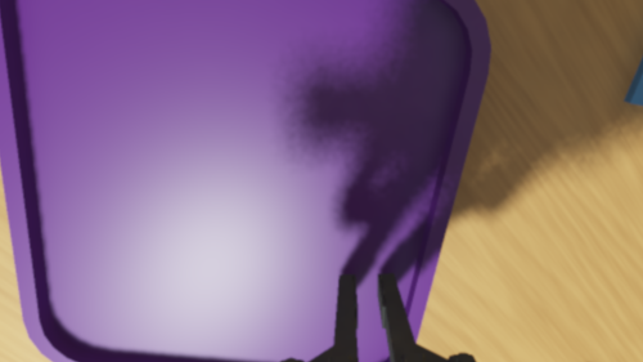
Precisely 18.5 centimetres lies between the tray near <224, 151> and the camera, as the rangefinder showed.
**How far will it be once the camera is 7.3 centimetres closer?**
11.2 centimetres

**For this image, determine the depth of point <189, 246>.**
20.2 centimetres

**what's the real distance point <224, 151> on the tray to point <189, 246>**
4.9 centimetres

